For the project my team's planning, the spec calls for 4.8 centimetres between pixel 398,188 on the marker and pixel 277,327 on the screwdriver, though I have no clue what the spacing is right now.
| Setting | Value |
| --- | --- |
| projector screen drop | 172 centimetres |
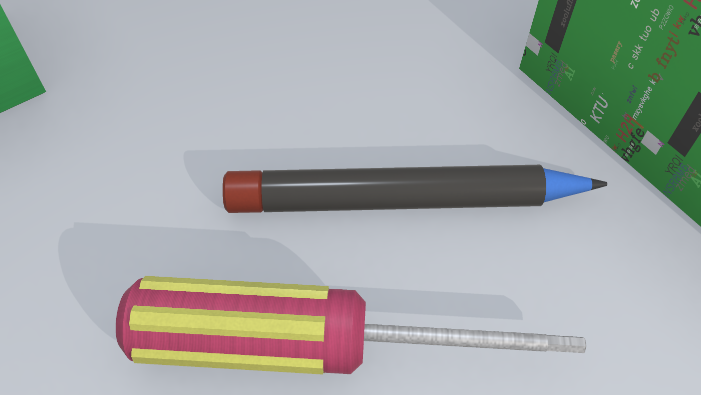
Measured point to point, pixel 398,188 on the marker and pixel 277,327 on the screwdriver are 6.2 centimetres apart.
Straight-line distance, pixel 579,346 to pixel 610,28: 9.8 centimetres.
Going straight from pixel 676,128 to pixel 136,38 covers 19.6 centimetres.
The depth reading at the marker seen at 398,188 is 20.4 centimetres.
